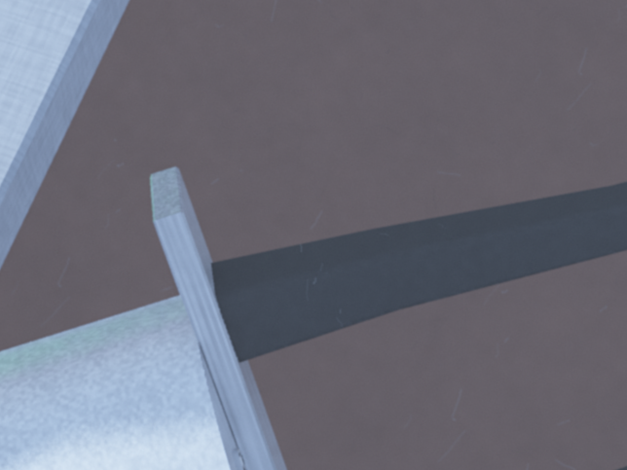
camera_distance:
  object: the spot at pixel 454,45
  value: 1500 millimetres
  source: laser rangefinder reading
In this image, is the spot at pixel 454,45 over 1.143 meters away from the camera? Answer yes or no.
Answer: Yes
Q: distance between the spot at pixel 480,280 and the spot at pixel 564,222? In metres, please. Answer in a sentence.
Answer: Between the spot at pixel 480,280 and the spot at pixel 564,222, the distance is 0.017 meters.
